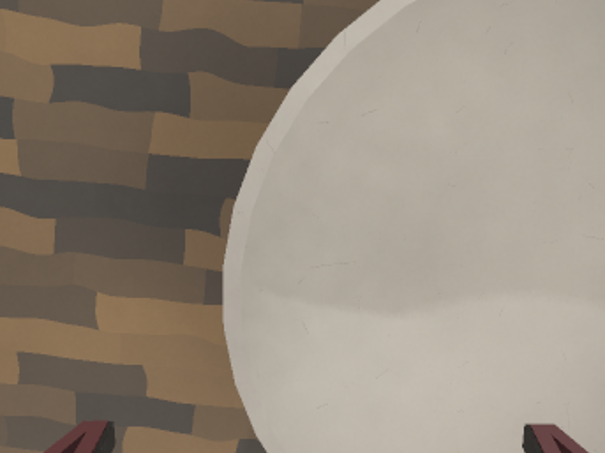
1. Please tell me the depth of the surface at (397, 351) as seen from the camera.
About 16.2 cm.
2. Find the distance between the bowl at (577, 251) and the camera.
About 15.6 cm.
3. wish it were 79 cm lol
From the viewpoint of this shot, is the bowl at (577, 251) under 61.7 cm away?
Yes.
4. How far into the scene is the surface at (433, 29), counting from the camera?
About 12.9 cm.
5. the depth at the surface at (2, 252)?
About 16.8 cm.
